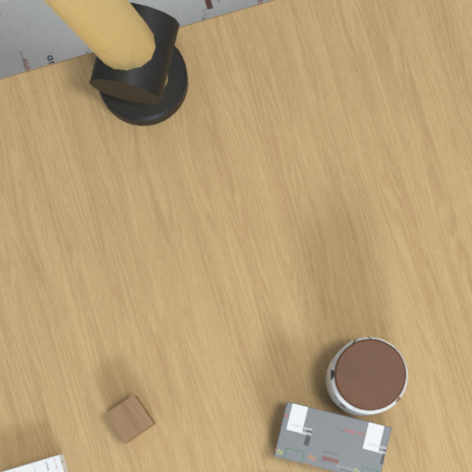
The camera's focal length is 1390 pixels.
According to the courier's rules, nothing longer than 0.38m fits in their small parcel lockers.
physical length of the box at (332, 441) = 0.13m.
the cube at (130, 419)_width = 0.04m.
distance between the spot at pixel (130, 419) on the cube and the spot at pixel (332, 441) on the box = 0.25m.
